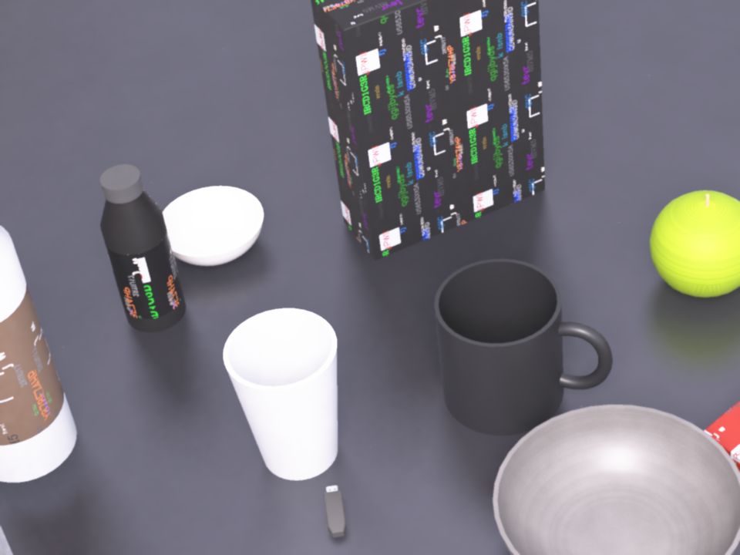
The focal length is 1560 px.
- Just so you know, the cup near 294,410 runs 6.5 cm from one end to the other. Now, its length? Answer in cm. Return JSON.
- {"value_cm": 6.5}
